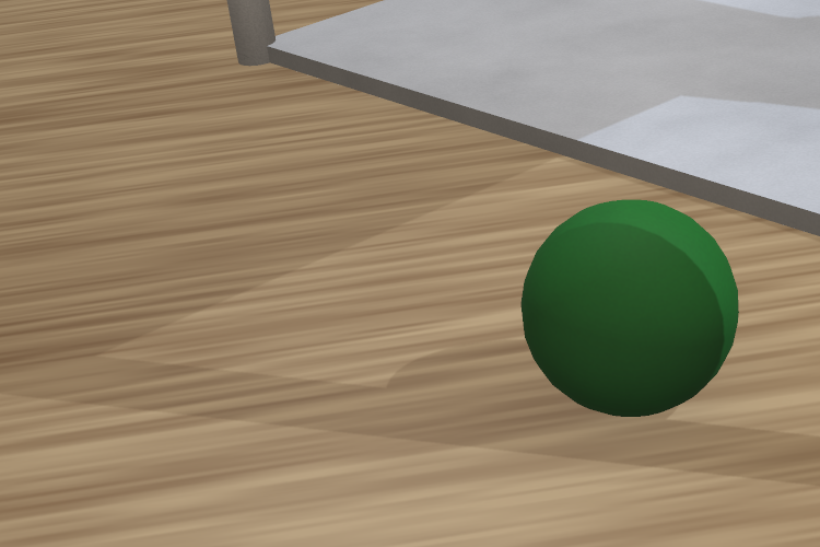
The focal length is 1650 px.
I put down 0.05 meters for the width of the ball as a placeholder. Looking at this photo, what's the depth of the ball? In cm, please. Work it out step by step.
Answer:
True span: about 4.1 cm
Opposite edges: (548, 238), (711, 377)
Span in the image = sqrt((711 - 548)^2 + (377 - 238)^2) = 214 px
Depth = focal length * true span / span in the image = 1650 * 4.1 / 214 = 31.6 cm
